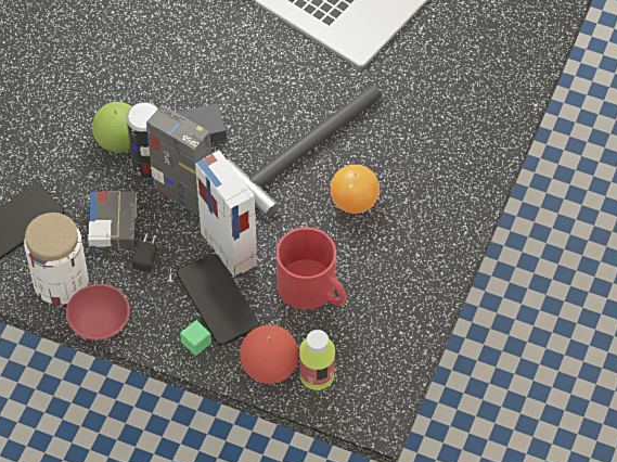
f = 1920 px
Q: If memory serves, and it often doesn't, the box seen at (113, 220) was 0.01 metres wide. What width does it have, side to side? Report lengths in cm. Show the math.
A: Distance from the camera ~ 289.2 cm
Opposite edges: (89, 220), (136, 220)
Apparent span = 136 - 89 = 47 px
Actual span = distance from the camera * apparent span / focal length = 289.2 * 47 / 1920 = 7.1 cm
